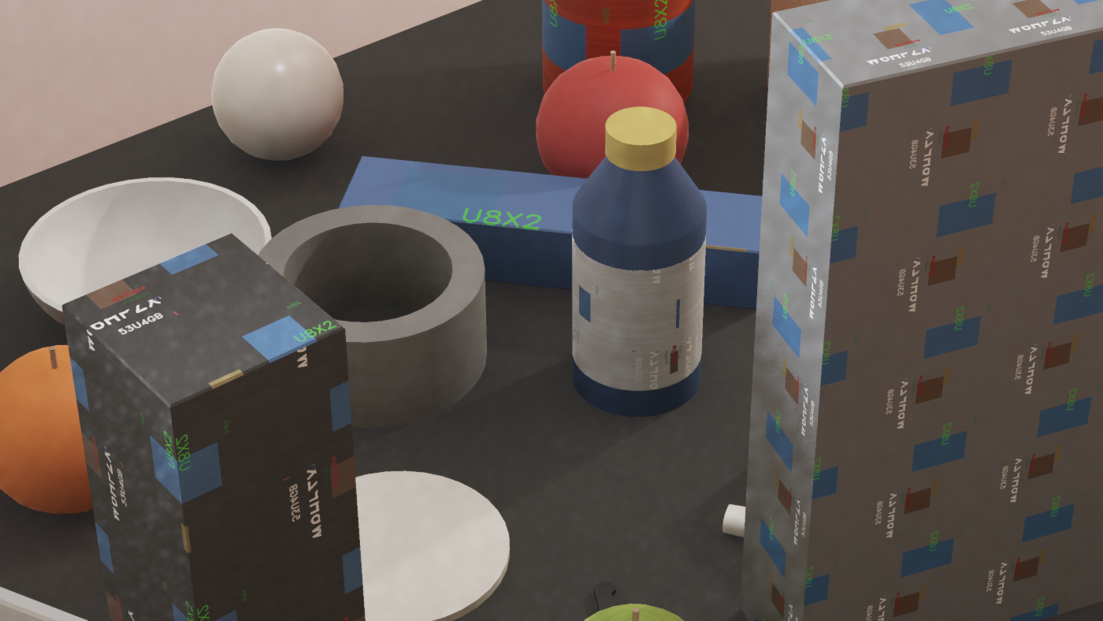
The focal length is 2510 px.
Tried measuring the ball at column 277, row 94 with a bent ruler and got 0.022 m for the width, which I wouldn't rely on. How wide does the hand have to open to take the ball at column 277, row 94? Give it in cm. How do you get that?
Depth ≈ 125.6 cm
Opposite edges: (211, 94), (343, 94)
Size in pixels = 343 − 211 = 132 px
Actual size = depth × size in pixels ÷ focal length = 125.6 × 132 ÷ 2510 = 6.6 cm
